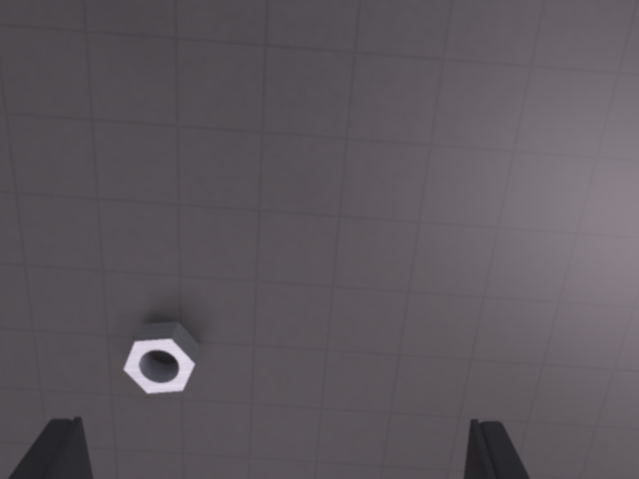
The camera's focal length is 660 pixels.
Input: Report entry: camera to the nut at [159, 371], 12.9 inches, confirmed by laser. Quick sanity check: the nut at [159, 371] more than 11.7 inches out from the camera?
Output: Yes
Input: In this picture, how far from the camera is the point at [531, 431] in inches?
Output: About 13.8 inches
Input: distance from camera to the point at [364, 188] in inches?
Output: About 11.6 inches
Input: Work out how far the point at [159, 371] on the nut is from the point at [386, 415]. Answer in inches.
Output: About 4.7 inches
